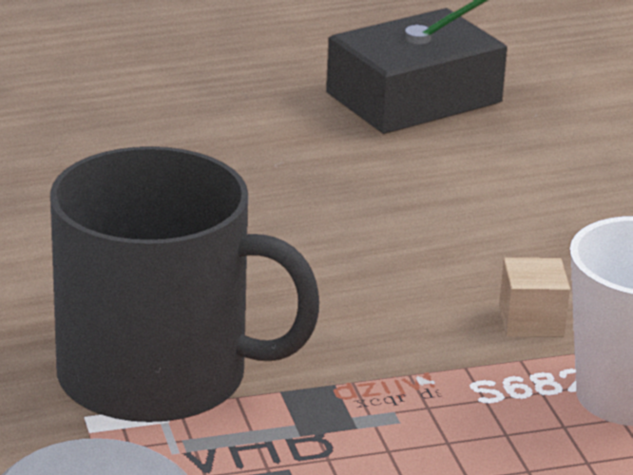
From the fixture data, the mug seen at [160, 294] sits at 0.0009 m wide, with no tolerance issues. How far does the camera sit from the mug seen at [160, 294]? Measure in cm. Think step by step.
0.0009 m can't be right, so I'll go by the picture.
Real span ~ 11.8 cm
Endpoints: (53, 287), (315, 278)
Span in pixels = sqrt((315 - 53)**2 + (287 - 278)**2) = 262 px
Focal length ~ 2030 px
Distance from the camera = focal length * real span / span in pixels = 2030 * 11.8 / 262 = 91.4 cm
